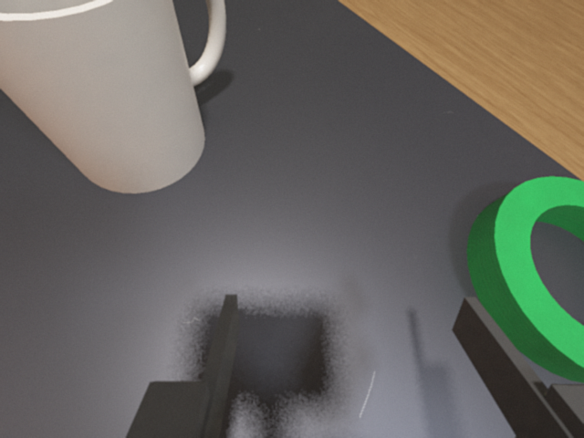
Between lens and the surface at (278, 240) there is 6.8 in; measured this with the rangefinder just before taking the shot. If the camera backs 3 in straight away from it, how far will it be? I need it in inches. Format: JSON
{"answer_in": 9.8}

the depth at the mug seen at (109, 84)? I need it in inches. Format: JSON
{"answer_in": 4.4}

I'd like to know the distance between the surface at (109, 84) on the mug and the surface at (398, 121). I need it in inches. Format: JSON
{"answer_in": 7.3}

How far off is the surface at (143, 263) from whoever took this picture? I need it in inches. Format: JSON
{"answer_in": 6.3}

